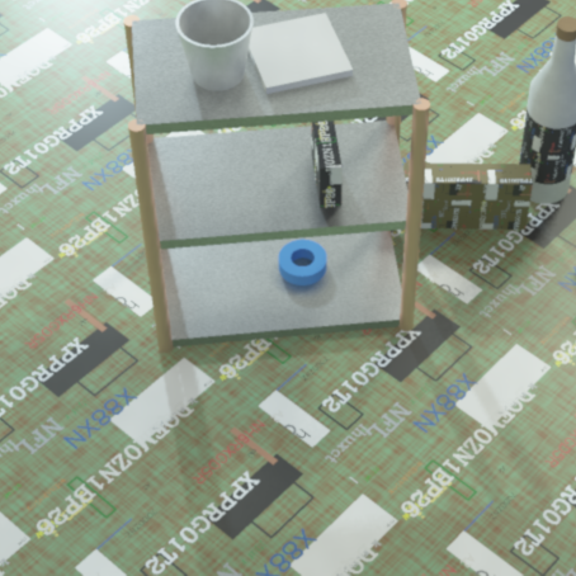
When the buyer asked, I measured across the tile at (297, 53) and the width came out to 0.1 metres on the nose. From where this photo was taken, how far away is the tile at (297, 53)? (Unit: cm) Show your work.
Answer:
Real size ≈ 10.0 cm (as stated)
Edge pixels: (253, 62), (339, 43)
Size in the image = √((339 - 253)² + (62 - 43)²) = 88 px
Focal length ≈ 1520 px
Depth = focal length × real size / size in the image = 1520 × 10.0 / 88 = 172.7 cm
